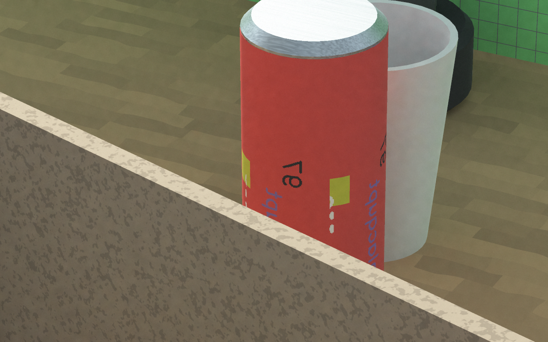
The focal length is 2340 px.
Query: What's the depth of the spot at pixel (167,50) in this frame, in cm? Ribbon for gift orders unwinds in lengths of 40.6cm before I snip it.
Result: Close to 111.7 cm.
